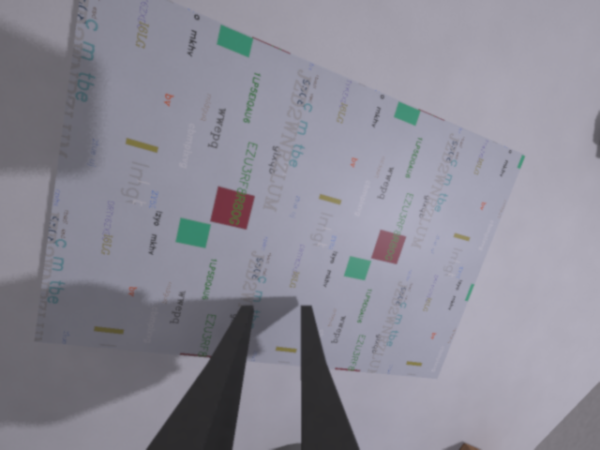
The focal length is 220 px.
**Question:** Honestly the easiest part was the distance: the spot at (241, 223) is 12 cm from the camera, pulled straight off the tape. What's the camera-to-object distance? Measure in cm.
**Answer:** 12 cm from the camera.

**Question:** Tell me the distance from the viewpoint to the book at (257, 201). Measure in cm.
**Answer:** Depth: 11.9 cm.

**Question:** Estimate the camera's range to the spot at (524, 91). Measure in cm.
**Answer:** 15.7 cm.

